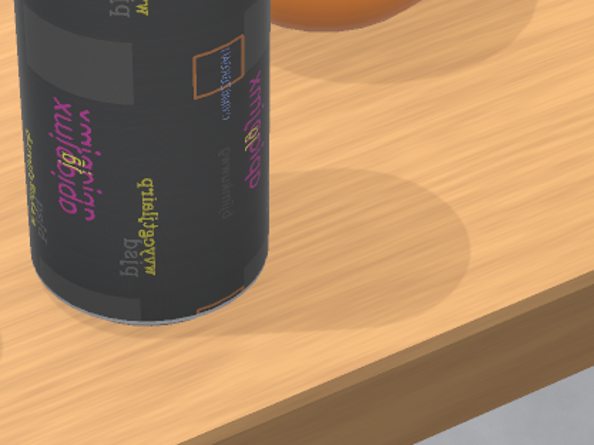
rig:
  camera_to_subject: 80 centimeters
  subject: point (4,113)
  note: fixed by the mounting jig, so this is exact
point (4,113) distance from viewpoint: 80 centimeters
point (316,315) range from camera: 73 centimeters
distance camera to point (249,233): 71.9 centimeters
